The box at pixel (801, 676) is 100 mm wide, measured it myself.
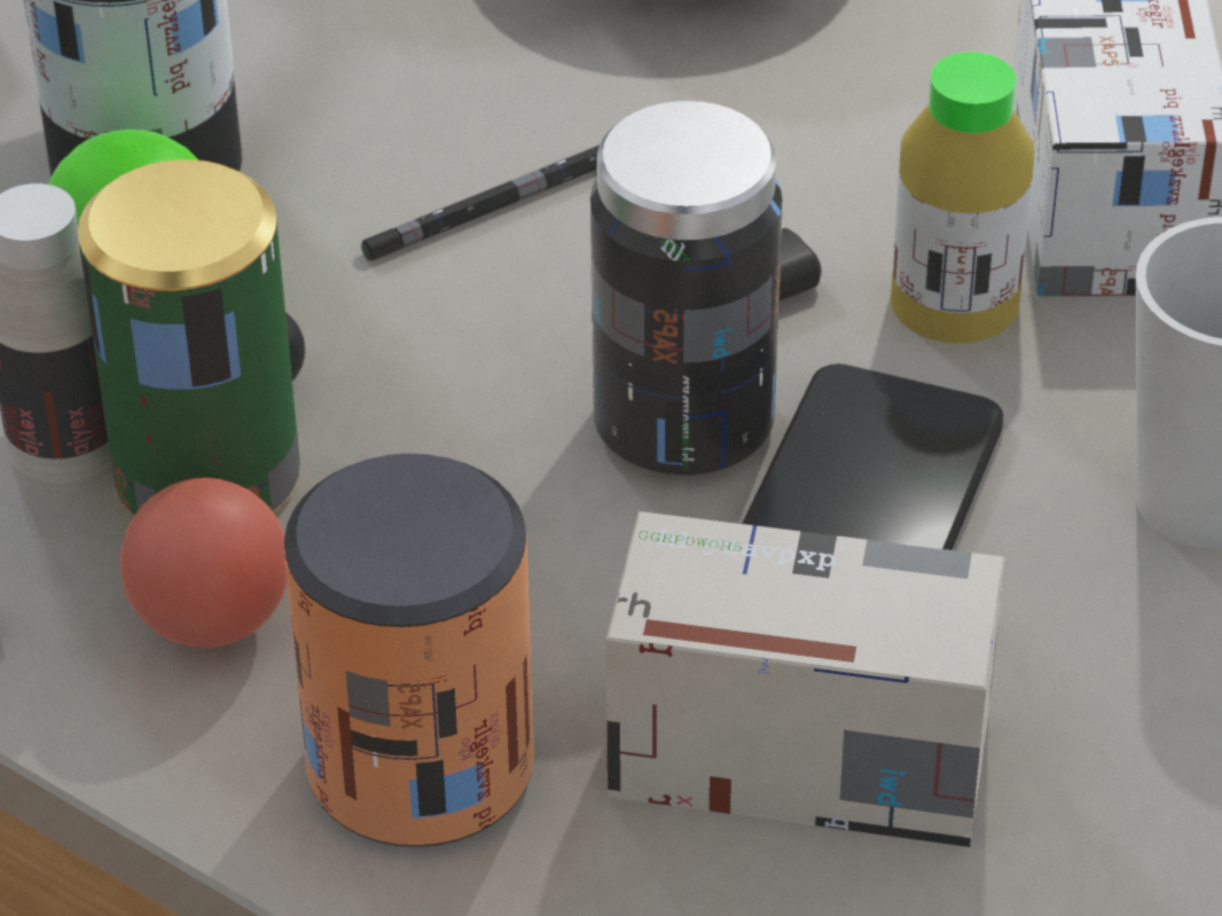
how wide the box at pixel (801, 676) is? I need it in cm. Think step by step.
True size = 10.0 cm (from the question)
No estimate is needed, so the answer is 10.0 cm.
